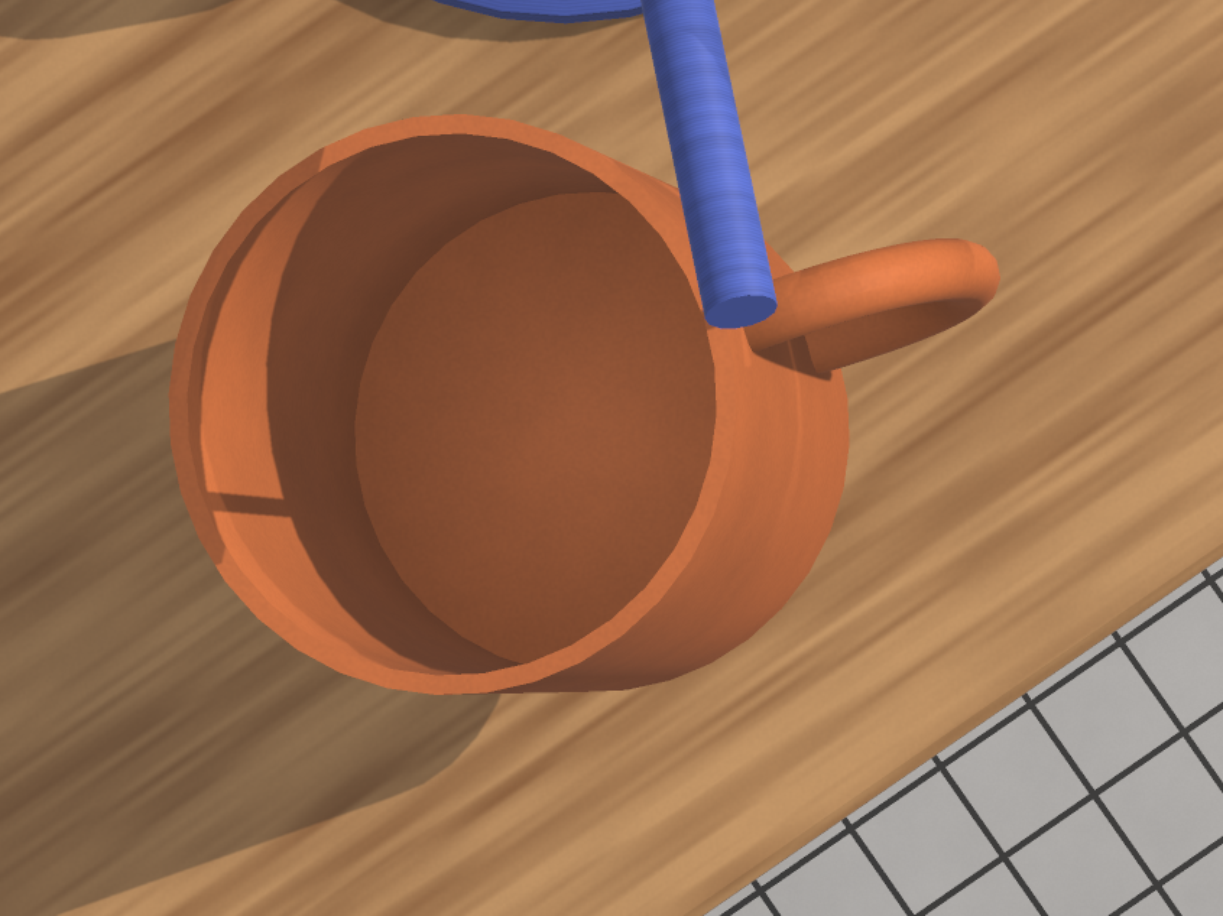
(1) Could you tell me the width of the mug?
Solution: I'd put it at 84 millimeters.
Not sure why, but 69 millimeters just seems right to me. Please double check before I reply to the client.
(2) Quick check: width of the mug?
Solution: My estimate is 84 millimeters.
